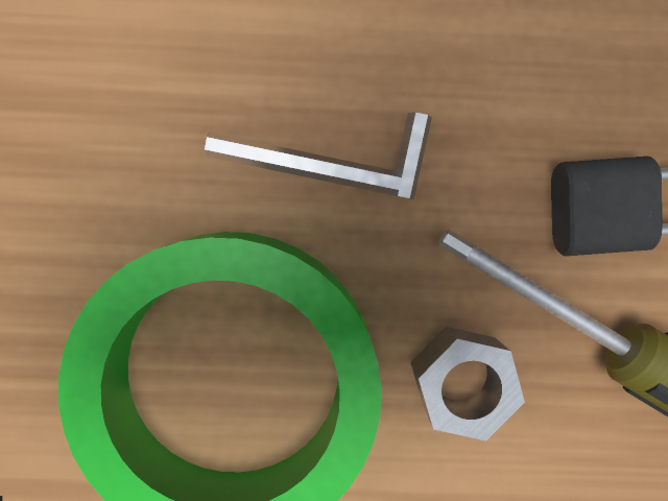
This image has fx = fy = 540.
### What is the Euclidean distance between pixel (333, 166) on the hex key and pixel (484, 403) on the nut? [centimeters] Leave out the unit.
9.8

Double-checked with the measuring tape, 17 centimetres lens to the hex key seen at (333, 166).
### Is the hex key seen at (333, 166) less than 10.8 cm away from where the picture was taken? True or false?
false

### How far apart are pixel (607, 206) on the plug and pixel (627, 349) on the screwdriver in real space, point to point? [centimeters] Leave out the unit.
4.6

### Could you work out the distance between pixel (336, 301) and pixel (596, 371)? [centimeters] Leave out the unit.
9.7

